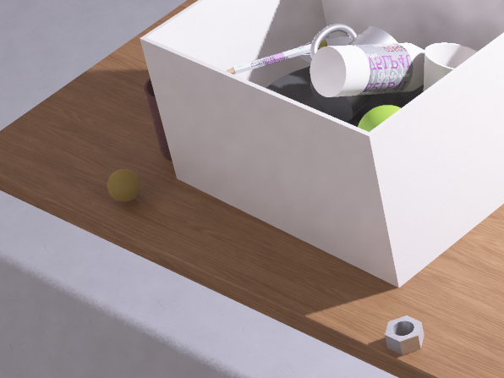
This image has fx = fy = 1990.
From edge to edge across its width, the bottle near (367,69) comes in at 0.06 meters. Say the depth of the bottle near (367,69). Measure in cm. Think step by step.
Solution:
True size: about 6.0 cm (your figure)
Opposite edges: (366, 45), (368, 94)
Apparent size = sqrt((368 - 366)^2 + (94 - 45)^2) = 49 px
Depth = focal length * true size / apparent size = 1990 * 6.0 / 49 = 243.7 cm
